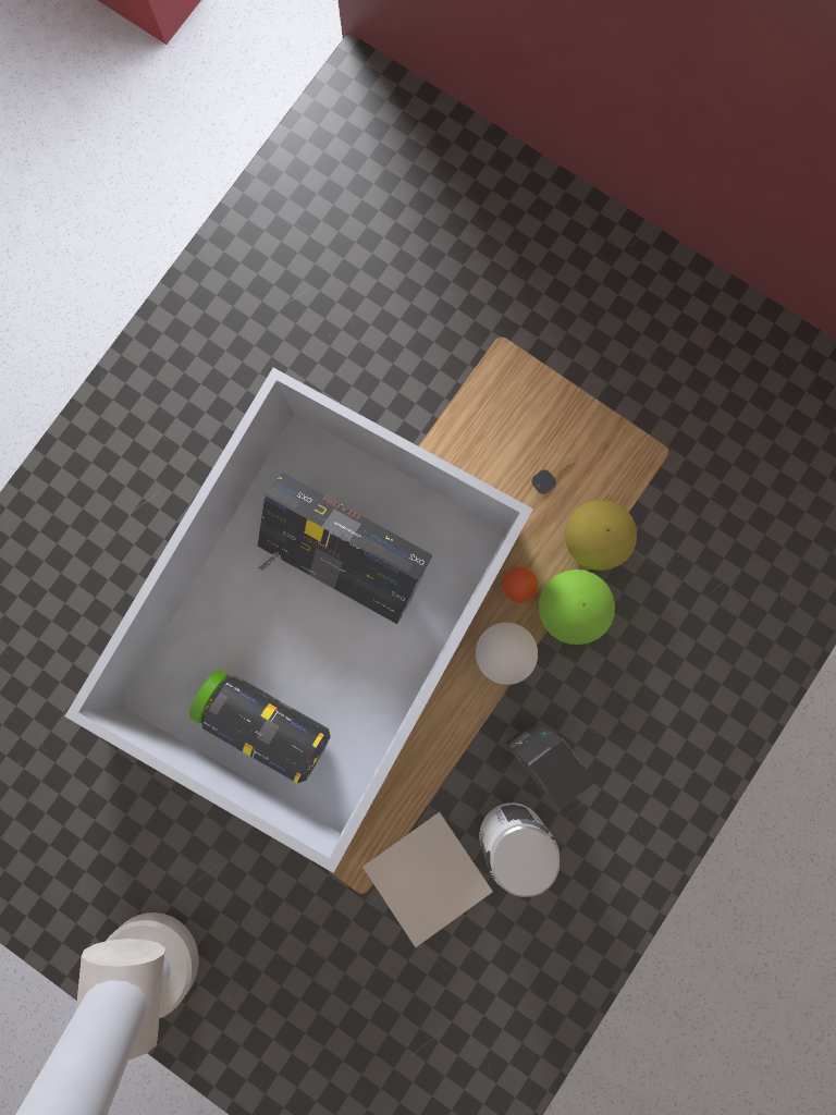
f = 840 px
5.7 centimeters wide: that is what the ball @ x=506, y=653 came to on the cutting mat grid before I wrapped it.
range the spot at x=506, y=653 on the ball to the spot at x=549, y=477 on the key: 19.4 centimeters
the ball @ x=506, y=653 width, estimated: 5.7 centimeters
